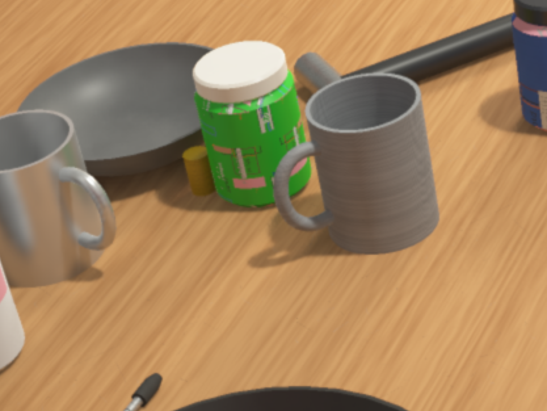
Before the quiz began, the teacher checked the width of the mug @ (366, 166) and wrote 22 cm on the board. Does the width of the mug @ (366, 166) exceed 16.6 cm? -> yes
